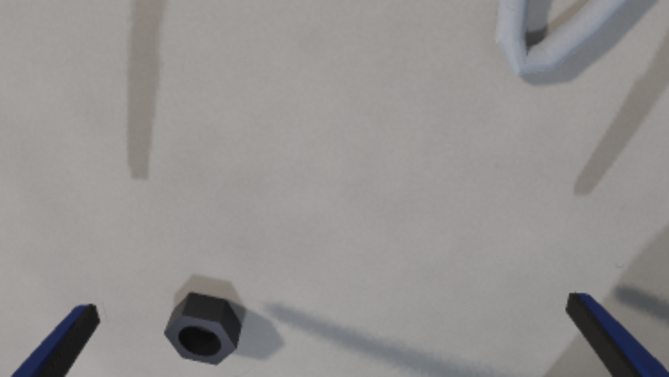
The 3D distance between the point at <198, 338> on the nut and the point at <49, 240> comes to 46 millimeters.
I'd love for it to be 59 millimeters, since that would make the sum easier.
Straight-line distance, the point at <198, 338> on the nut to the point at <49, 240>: 46 millimeters.
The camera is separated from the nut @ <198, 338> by 117 millimeters.
